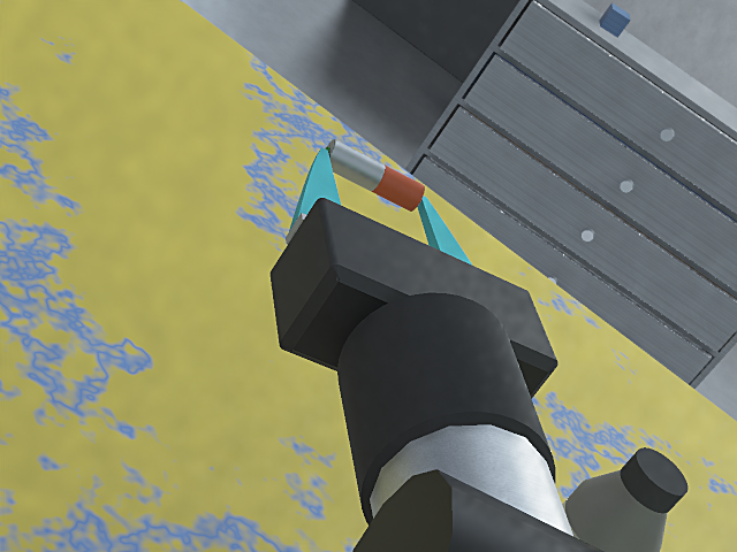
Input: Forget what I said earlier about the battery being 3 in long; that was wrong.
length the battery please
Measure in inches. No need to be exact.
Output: 2
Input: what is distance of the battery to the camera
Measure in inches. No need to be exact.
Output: 25
